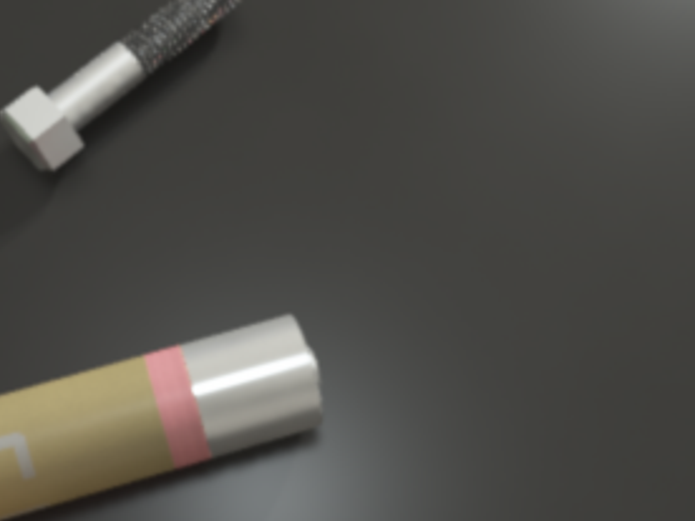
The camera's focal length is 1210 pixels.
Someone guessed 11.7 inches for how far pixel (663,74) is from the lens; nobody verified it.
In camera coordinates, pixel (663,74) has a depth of 8.9 inches.
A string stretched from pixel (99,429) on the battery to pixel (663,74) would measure 4.8 inches.
